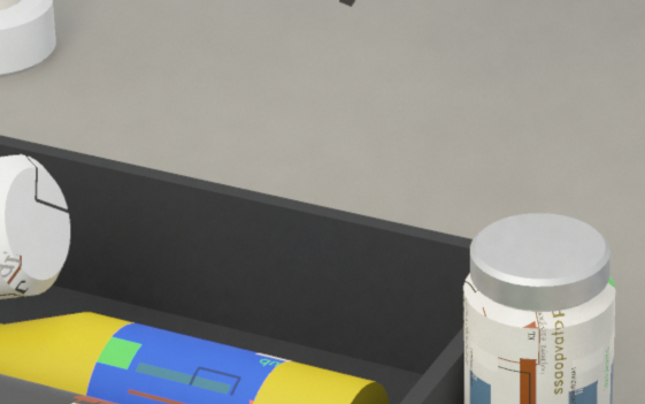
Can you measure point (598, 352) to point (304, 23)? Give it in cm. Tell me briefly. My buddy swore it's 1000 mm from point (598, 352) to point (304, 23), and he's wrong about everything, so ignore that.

About 53.2 centimetres apart.

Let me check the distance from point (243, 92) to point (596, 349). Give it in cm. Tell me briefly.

~46.2 centimetres

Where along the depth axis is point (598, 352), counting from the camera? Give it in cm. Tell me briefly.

Maybe 110.1 centimetres.

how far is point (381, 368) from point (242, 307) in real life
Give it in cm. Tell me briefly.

Somewhere around 7.4 centimetres.

